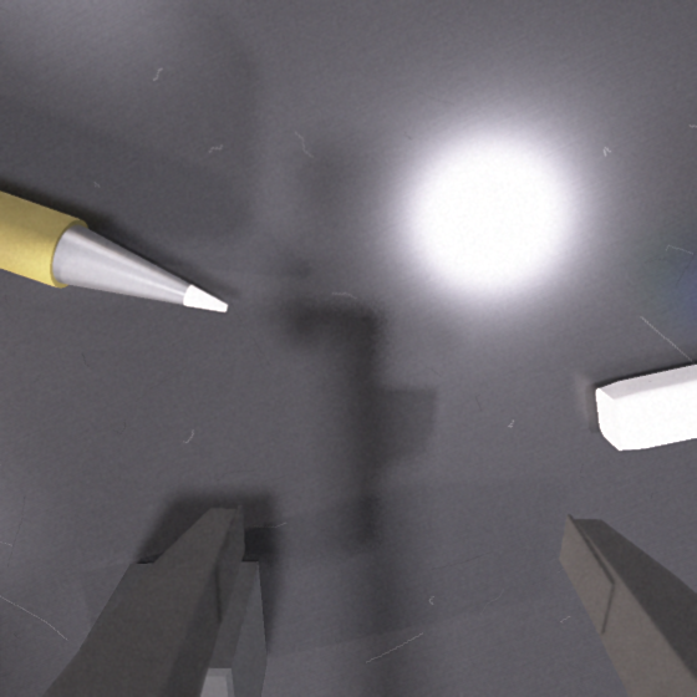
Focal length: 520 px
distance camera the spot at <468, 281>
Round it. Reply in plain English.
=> The spot at <468, 281> sits 0.14 m from the camera.
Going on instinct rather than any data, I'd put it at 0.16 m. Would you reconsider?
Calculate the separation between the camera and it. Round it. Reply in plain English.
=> Seen from the camera, the spot at <468, 281> lies at a depth of 0.14 m.
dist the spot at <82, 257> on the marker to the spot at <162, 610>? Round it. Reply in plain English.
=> The segment joining the spot at <82, 257> on the marker and the spot at <162, 610> has a length of 0.09 m.
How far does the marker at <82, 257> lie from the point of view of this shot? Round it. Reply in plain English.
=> Measured from the camera, the marker at <82, 257> is 0.12 m away.
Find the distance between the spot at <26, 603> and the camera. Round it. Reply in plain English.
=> The range from the camera to the spot at <26, 603> is 0.17 m.
